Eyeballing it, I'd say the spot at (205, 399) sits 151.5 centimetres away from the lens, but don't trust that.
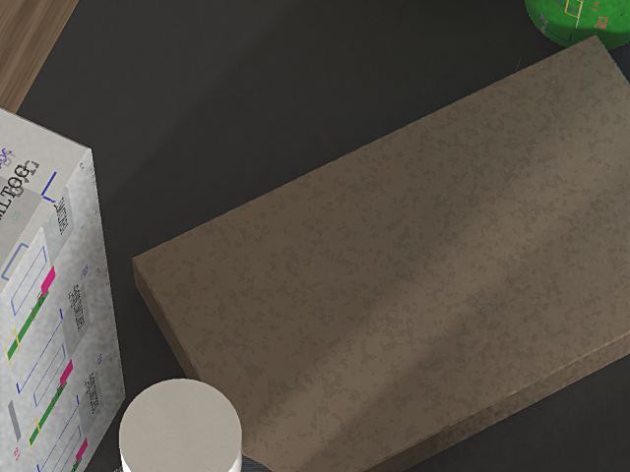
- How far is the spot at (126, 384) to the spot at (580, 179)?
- I'd say 19 centimetres.
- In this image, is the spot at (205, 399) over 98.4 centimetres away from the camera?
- No
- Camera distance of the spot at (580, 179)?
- It's roughly 92.7 centimetres from the lens.
